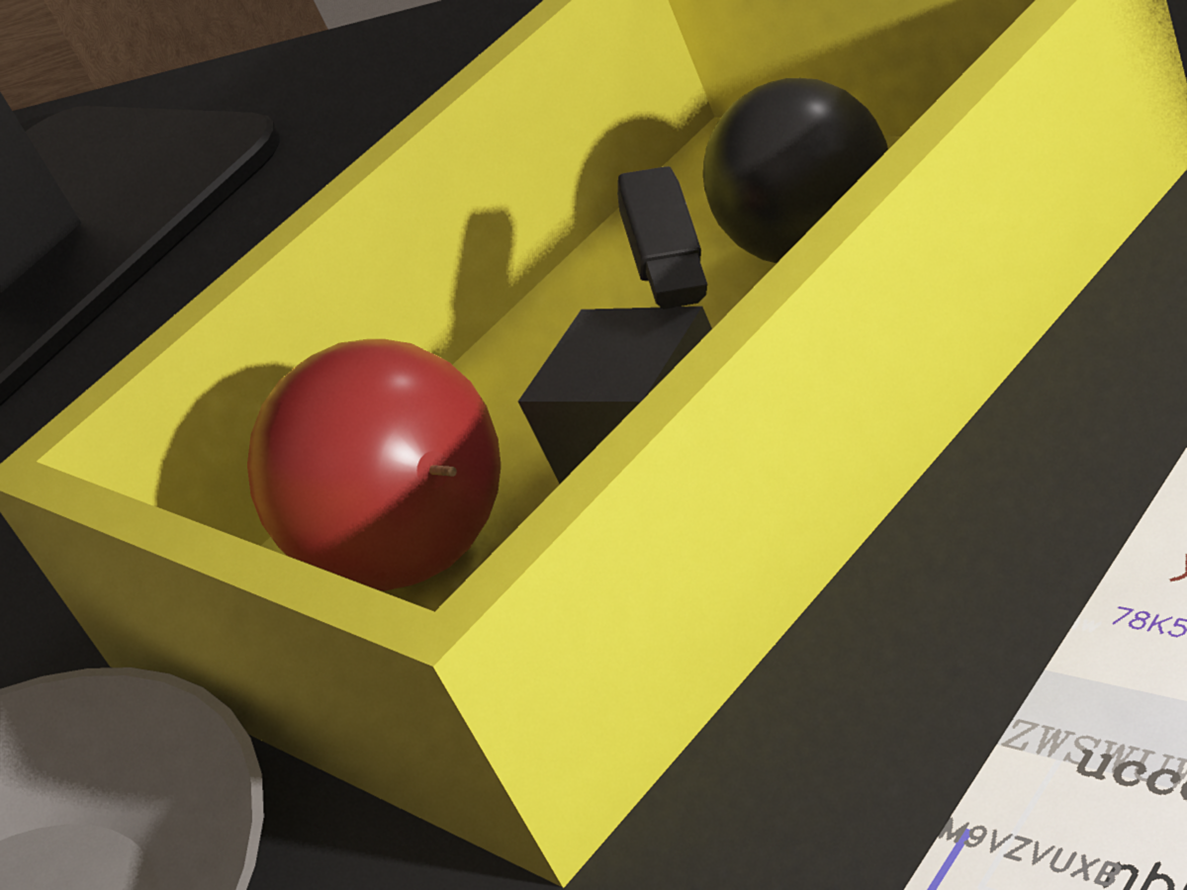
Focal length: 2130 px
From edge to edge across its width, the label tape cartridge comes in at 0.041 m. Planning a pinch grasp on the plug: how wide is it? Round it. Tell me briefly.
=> Close to 0.02 m.
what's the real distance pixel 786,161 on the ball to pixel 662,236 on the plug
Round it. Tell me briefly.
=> 0.05 m
